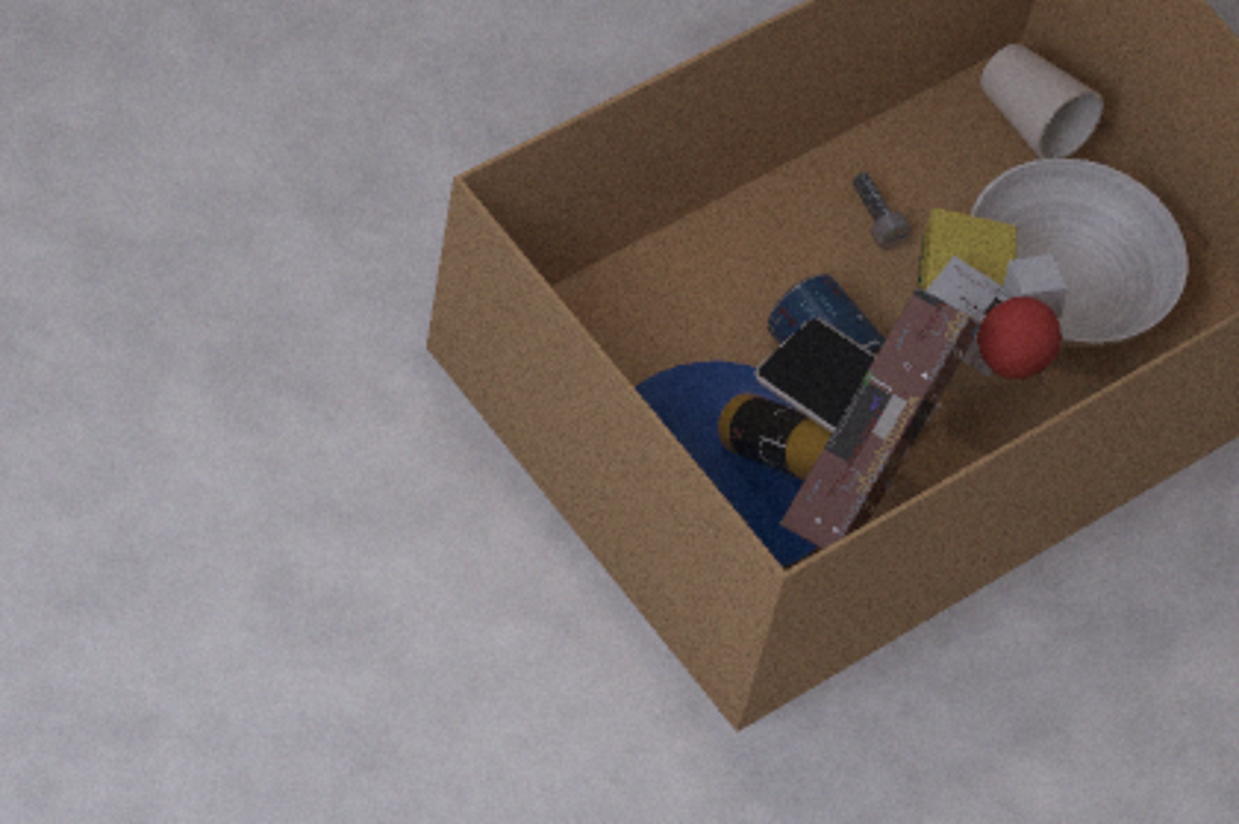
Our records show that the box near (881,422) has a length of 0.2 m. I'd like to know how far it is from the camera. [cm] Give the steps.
Physical size = 20.0 cm (given)
Edges: (812, 543), (947, 308)
Size in pixels = √((947 − 812)² + (543 − 308)²) = 271 px
Focal length ≈ 4420 px
Distance from the camera = focal length × physical size ÷ size in pixels = 4420 × 20.0 ÷ 271 = 326.2 cm
